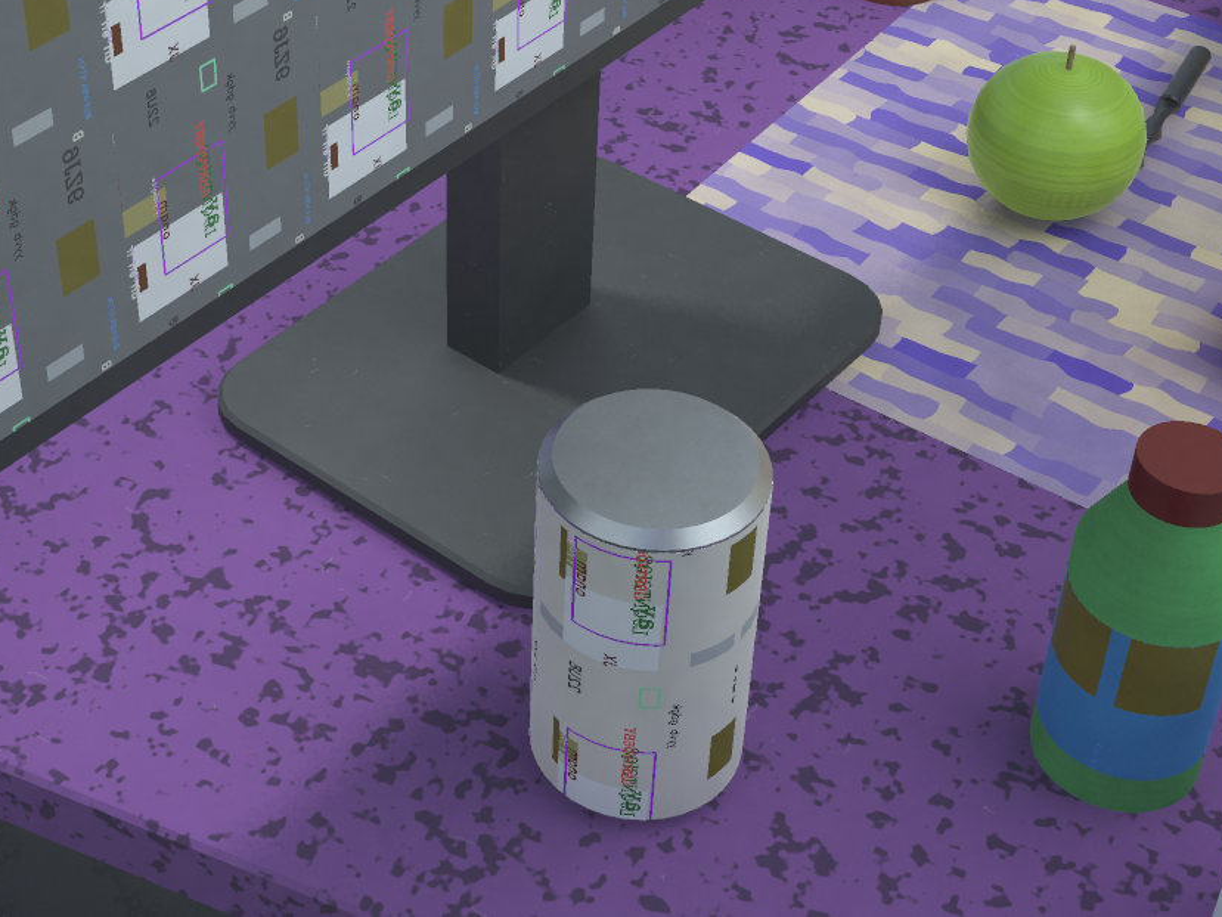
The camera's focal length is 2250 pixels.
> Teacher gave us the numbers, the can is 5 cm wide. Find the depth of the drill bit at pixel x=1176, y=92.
about 75.8 cm
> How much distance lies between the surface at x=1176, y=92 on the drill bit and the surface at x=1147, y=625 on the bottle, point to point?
about 31.3 cm
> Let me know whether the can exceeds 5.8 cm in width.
no
